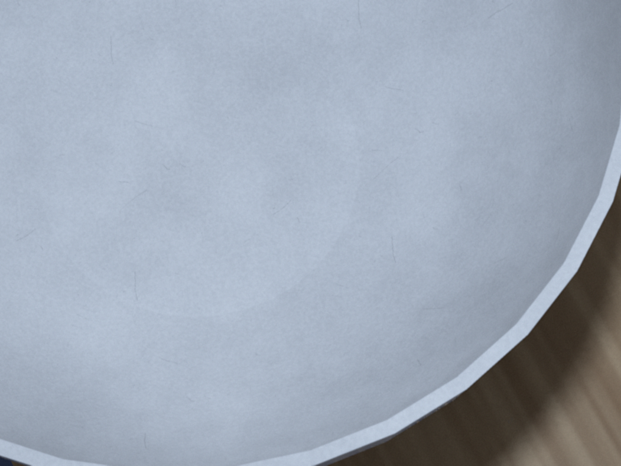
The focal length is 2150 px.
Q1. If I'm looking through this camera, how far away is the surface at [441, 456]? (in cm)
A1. 48.7

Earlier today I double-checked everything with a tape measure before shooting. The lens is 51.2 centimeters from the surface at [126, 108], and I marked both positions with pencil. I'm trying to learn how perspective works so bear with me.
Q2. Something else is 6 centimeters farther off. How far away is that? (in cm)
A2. 57.2

